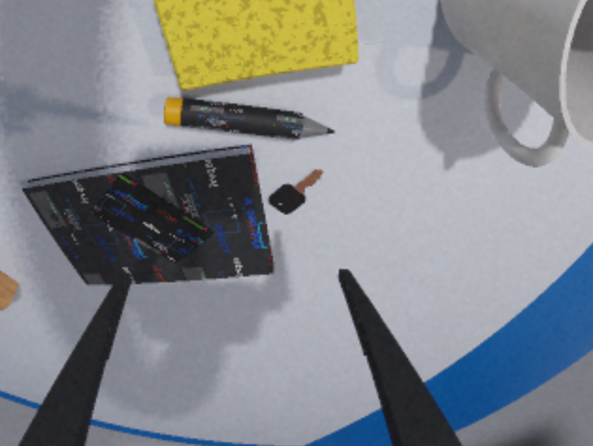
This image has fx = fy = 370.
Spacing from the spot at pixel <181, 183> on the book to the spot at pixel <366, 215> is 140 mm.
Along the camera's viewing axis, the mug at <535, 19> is 105 mm out.
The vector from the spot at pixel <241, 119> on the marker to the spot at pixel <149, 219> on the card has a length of 106 mm.
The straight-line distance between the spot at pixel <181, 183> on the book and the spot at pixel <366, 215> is 140 mm.
